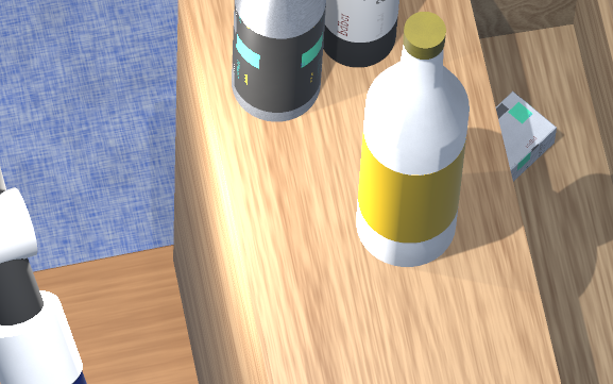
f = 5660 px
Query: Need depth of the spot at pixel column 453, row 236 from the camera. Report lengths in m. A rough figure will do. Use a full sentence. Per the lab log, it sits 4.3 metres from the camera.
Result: Relative to the camera, the spot at pixel column 453, row 236 sits at a depth of 4.3 metres.
